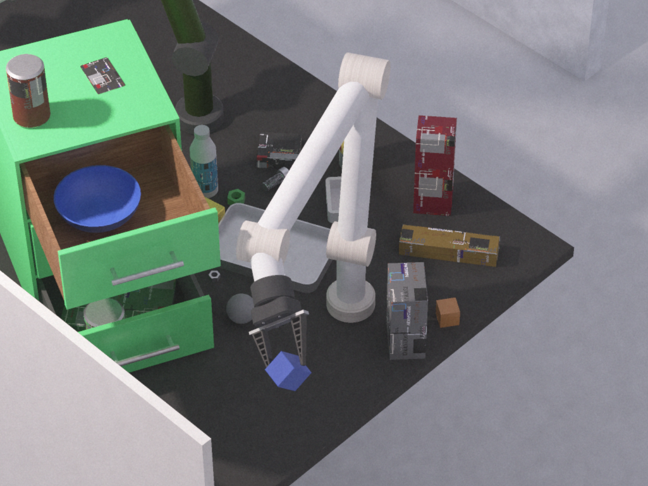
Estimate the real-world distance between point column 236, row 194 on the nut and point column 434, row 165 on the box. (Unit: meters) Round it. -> approximately 0.4m
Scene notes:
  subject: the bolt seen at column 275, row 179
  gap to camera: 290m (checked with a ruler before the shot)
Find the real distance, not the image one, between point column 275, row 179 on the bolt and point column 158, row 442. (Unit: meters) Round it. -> approximately 0.8m
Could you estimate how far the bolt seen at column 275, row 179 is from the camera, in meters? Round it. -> Roughly 4.4m. The 290m figure must have the wrong number or unit.
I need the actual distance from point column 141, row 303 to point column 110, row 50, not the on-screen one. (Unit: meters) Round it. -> approximately 0.5m
